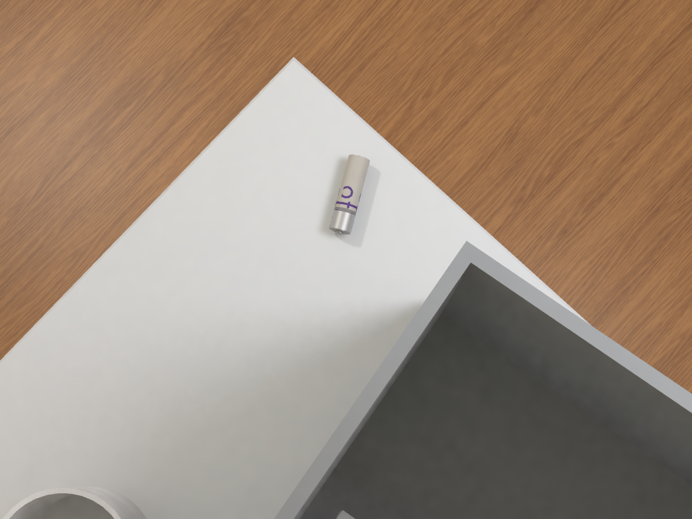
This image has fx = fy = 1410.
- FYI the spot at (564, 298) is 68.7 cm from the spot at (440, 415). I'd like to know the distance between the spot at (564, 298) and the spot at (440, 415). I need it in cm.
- 68.7 cm
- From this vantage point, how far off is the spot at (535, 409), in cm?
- approximately 90.4 cm
